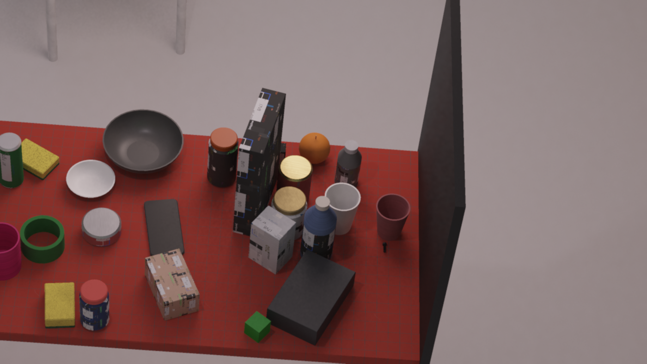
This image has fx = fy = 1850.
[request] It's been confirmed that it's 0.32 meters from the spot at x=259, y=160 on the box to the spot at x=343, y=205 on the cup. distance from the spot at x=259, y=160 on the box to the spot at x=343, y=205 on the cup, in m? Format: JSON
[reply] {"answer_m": 0.32}
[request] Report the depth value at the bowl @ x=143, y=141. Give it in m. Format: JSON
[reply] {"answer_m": 4.32}
